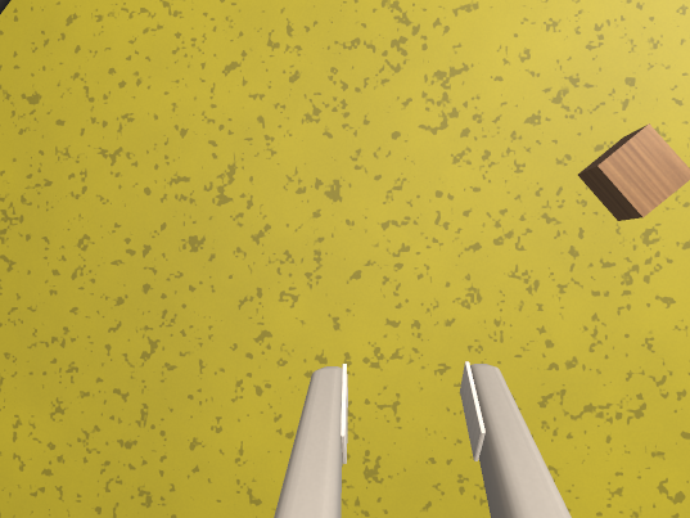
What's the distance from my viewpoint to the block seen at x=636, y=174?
136mm.
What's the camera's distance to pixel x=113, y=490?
177mm.
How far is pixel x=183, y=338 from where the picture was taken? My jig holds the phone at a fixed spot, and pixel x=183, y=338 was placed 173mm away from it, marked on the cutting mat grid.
173mm.
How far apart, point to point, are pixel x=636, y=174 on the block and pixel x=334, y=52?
107mm.
